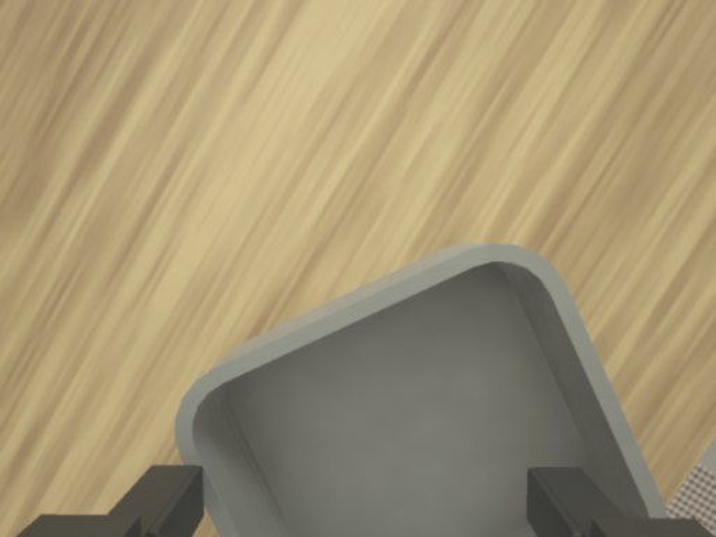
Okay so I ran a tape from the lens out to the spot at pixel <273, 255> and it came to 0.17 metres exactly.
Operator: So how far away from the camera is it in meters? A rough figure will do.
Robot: Using the given value, 0.17 metres.
